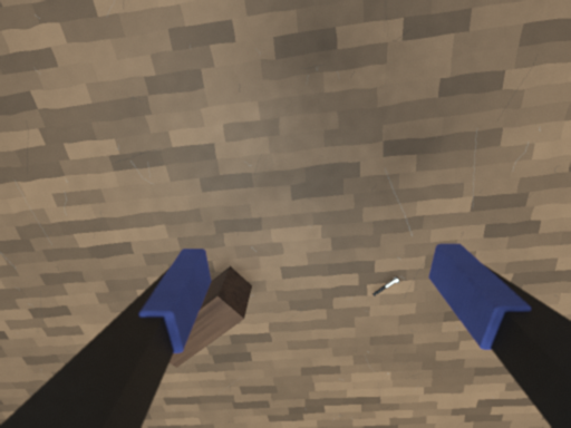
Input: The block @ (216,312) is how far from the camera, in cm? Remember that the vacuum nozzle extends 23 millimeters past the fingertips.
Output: Approximately 17.3 centimetres
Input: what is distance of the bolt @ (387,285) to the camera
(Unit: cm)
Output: Approximately 19.7 centimetres
